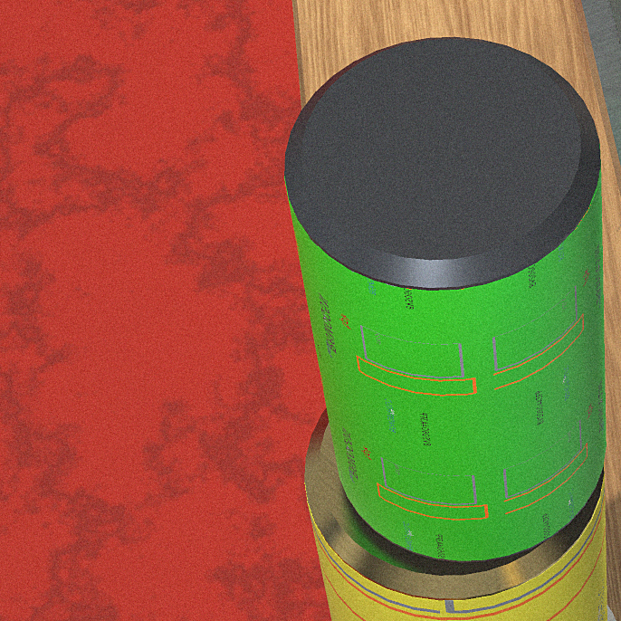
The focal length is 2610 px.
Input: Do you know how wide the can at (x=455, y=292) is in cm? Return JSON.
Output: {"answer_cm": 6.4}
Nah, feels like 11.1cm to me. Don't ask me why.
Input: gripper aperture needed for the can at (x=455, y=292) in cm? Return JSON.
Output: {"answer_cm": 6.4}
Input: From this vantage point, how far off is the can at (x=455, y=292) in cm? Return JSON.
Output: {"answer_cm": 52.6}
